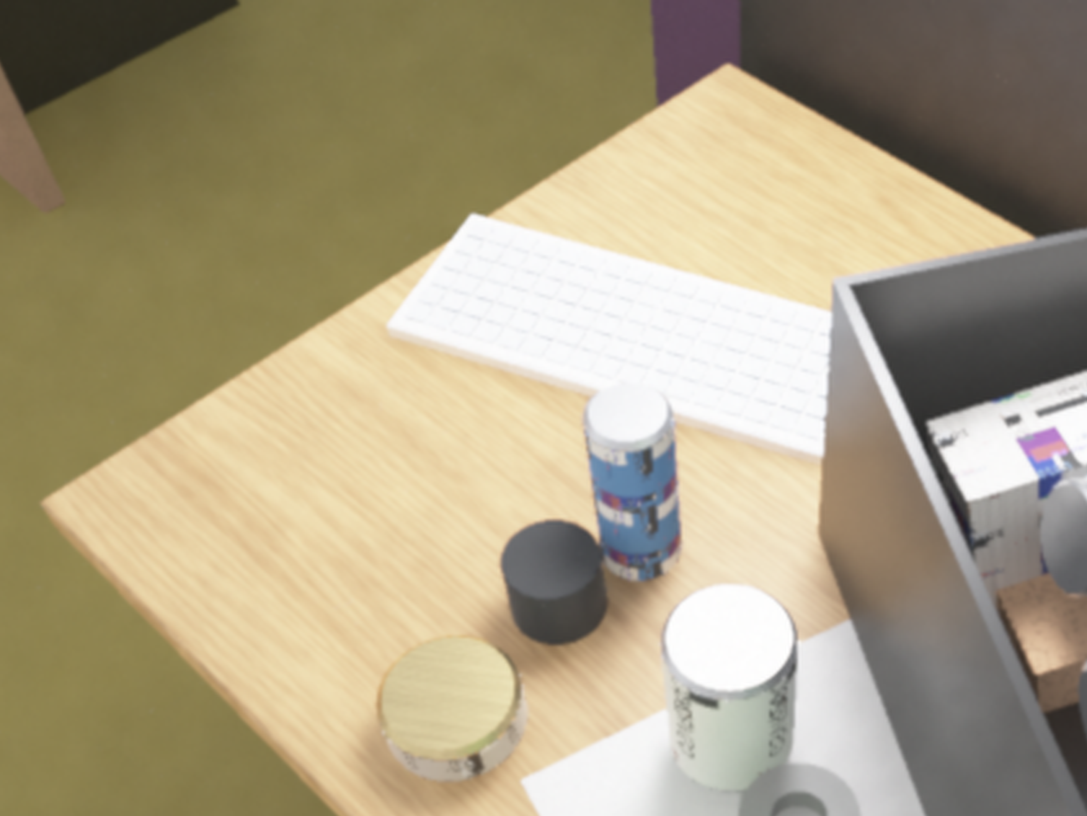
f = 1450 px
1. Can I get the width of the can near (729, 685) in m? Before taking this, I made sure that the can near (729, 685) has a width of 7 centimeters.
0.07 meters
